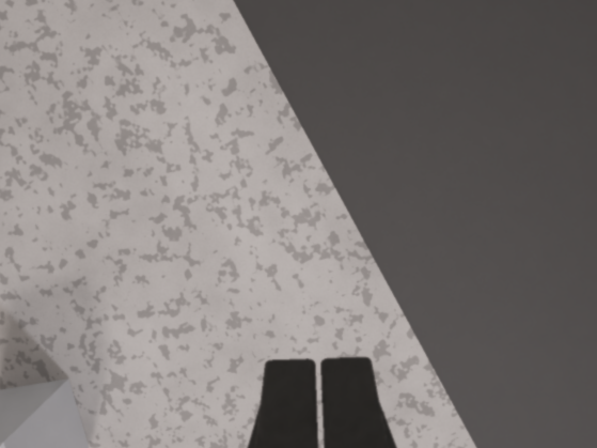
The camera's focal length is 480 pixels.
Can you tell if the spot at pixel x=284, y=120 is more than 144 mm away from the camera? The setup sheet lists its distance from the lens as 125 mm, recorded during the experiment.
No
